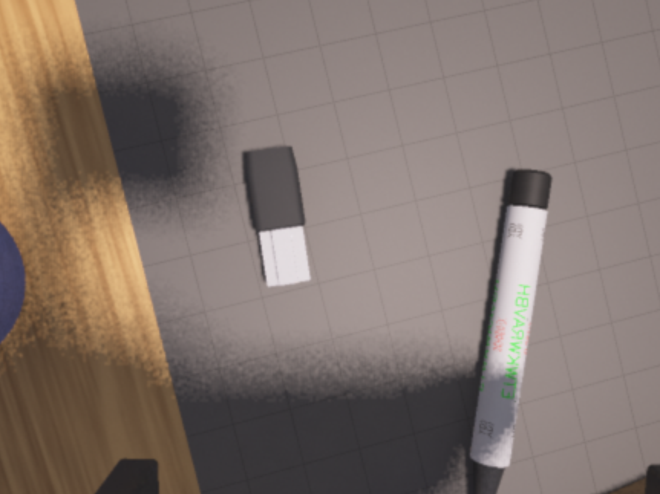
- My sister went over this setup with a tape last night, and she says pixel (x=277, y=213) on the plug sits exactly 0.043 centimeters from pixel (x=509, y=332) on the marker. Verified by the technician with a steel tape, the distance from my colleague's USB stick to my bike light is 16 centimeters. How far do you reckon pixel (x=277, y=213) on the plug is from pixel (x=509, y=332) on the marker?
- That 0.043 centimeters doesn't fit this picture. I'd estimate 7.2 centimeters.
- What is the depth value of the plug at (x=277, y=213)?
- 17.3 centimeters
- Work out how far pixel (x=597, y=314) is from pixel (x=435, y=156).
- 6.8 centimeters
